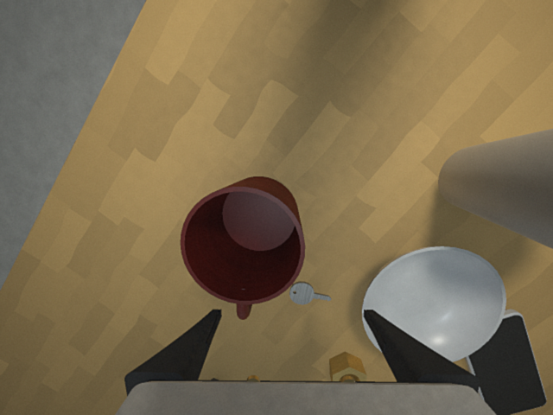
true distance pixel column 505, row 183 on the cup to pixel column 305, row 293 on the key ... 8 in
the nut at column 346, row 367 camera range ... 9 in
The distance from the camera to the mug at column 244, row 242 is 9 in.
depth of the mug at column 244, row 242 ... 9 in
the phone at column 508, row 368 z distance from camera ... 9 in
